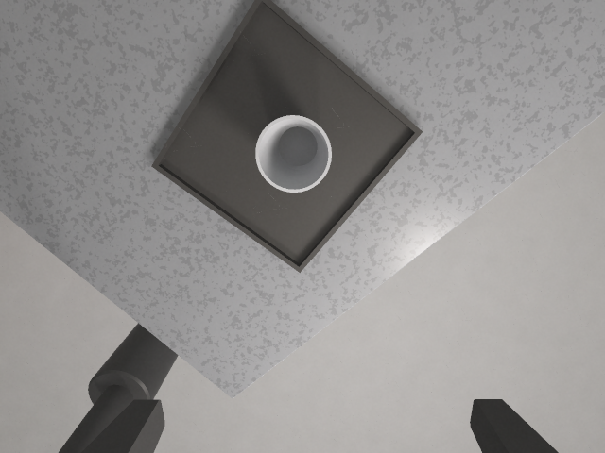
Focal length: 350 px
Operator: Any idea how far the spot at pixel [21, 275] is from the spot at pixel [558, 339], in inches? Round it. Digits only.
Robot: 95
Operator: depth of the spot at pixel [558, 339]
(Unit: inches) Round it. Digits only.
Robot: 61
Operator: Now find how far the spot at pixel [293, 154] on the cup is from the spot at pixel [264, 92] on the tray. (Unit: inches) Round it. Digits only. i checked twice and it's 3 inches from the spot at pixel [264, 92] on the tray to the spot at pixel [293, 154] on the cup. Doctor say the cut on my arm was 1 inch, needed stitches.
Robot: 3
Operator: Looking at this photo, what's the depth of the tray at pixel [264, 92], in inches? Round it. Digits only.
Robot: 16
